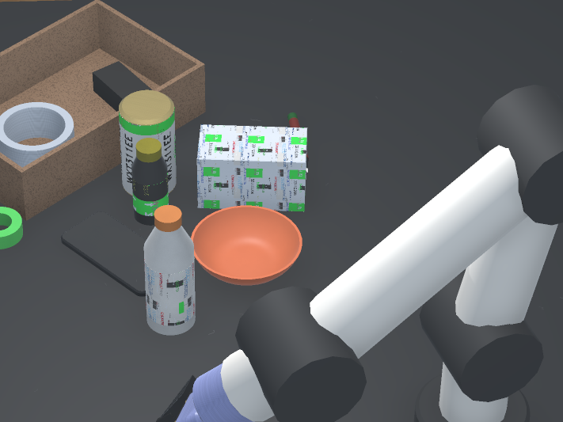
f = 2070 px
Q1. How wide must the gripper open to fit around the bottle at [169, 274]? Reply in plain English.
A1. Looks like 0.05 m.

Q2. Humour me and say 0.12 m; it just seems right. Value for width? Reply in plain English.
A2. Roughly 0.05 m.

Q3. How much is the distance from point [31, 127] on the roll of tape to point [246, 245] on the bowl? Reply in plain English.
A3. That's roughly 0.34 m.

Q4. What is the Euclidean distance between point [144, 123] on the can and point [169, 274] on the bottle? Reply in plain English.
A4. I get 0.24 m.

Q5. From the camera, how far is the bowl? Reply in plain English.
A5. Roughly 2.44 m from the viewpoint.

